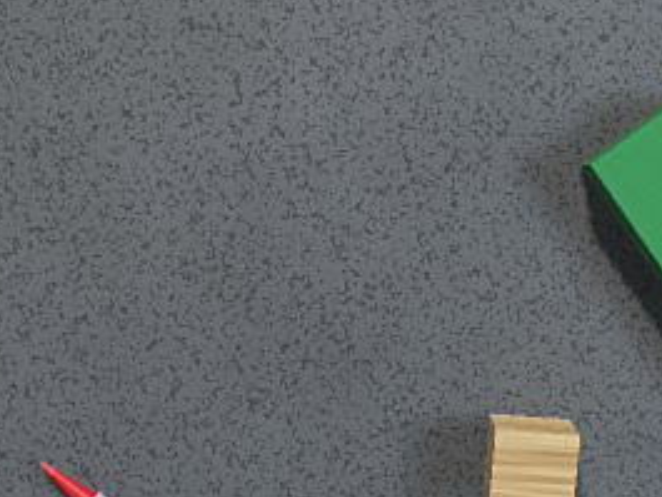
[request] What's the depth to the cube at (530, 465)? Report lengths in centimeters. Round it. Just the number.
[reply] 36
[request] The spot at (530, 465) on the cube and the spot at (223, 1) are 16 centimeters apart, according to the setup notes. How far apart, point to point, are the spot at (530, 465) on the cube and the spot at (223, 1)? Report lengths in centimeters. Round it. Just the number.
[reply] 16
